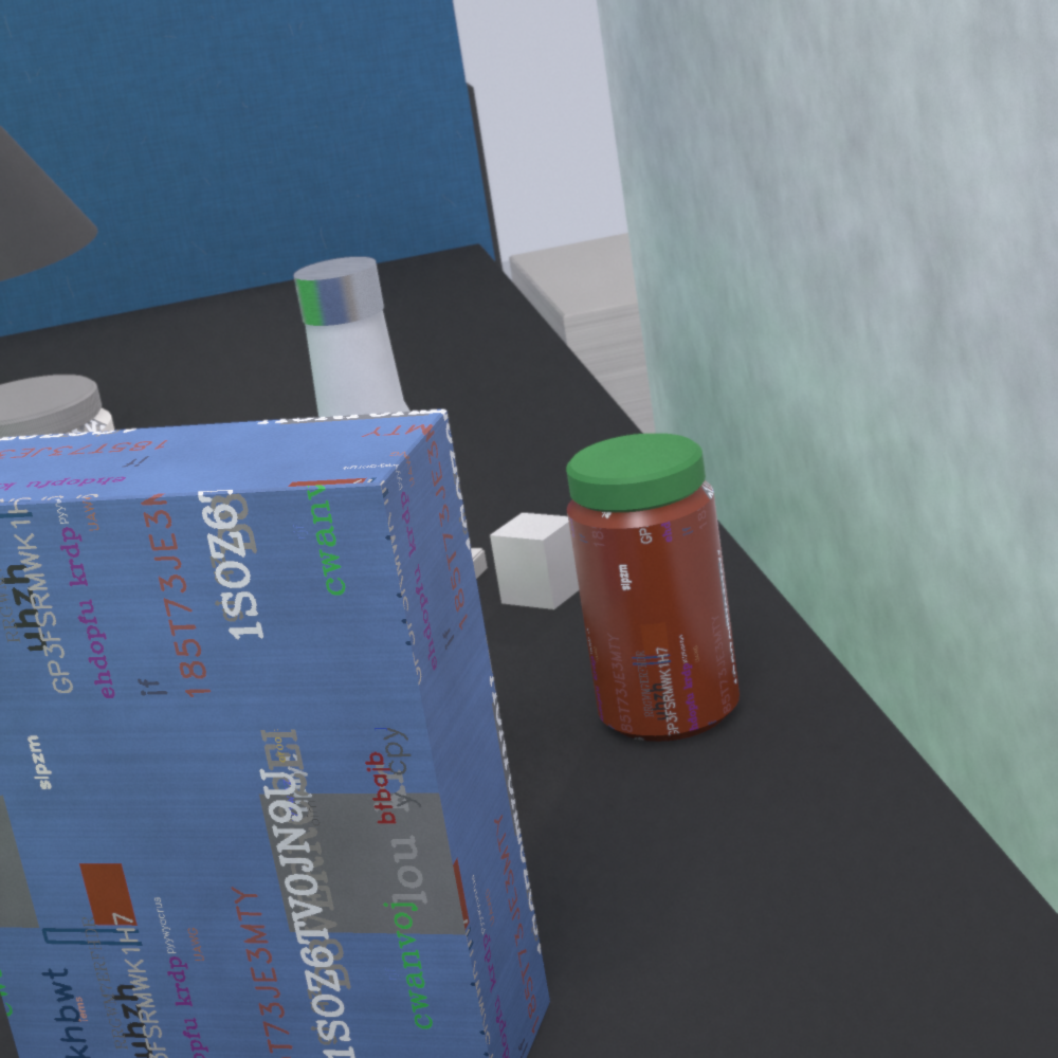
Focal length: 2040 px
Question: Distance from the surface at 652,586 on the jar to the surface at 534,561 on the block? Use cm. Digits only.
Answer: 18.2

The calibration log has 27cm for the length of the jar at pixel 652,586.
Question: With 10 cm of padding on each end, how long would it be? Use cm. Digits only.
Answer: 47

